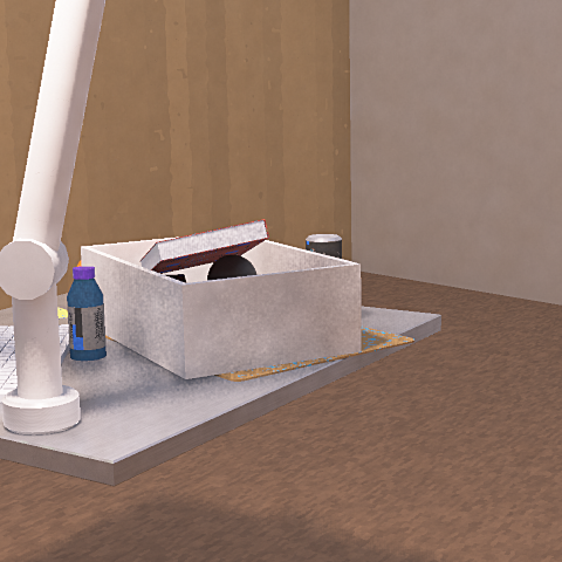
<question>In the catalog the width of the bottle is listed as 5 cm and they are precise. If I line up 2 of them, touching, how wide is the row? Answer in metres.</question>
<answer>0.1 m.</answer>
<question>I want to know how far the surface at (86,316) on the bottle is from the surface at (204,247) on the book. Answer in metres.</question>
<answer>0.2 m.</answer>
